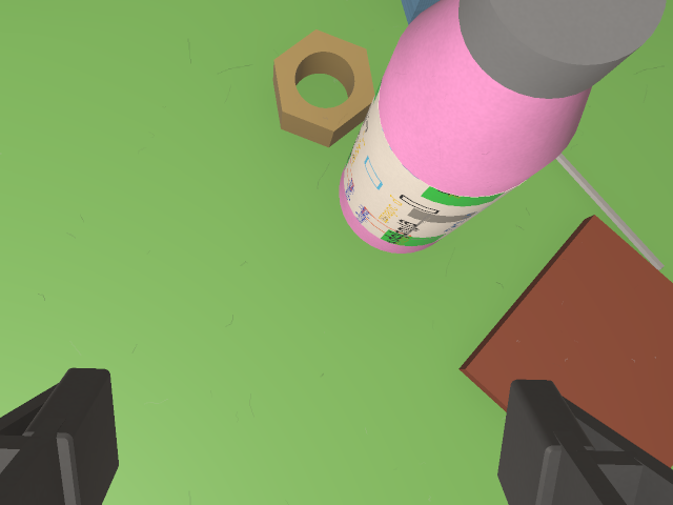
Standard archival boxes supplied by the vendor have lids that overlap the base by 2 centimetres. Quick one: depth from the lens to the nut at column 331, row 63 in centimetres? 23.1 centimeters
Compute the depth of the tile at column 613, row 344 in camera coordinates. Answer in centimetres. 22.8 centimeters
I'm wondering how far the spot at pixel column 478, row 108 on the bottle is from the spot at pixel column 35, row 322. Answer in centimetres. 16.3 centimeters
